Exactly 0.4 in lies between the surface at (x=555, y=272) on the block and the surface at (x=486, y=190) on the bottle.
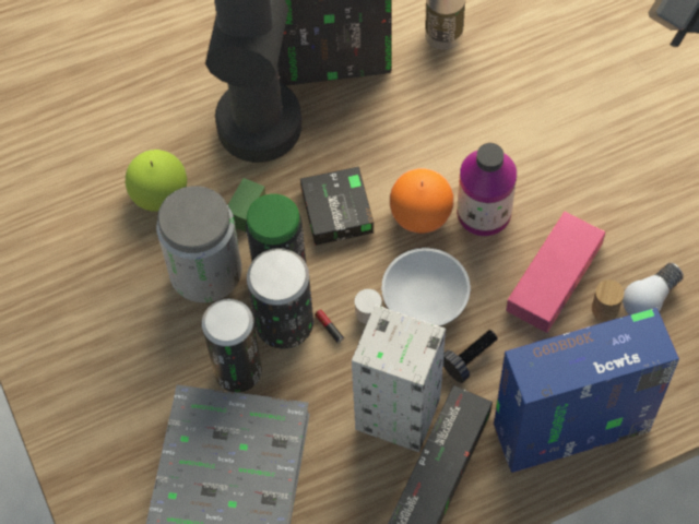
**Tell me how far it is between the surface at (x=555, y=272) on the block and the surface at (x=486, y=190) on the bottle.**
It looks closer to 0.4 feet, so I'd double-check that 0.4 in.

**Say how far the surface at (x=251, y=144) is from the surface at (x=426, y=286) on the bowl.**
~0.9 feet

